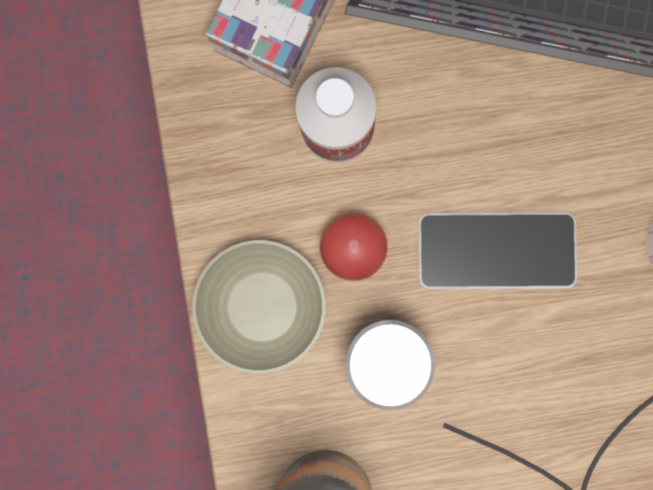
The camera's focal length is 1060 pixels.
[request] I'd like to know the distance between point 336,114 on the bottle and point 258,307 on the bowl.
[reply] about 217 mm
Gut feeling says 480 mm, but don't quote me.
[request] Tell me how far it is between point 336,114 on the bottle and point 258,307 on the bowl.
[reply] about 217 mm
